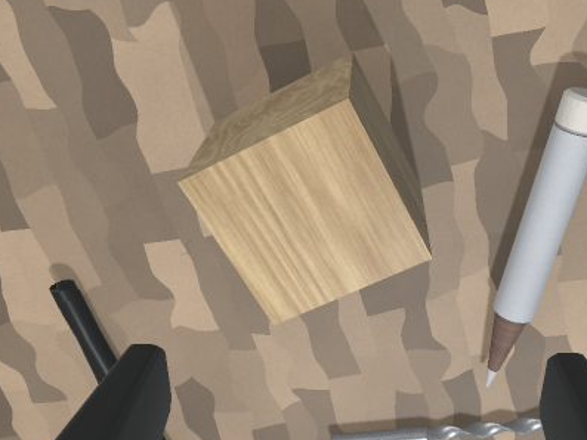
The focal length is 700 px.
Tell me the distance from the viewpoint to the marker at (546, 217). It's roughly 16.9 centimetres from the lens.
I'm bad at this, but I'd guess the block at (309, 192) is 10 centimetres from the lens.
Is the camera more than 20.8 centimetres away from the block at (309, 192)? no
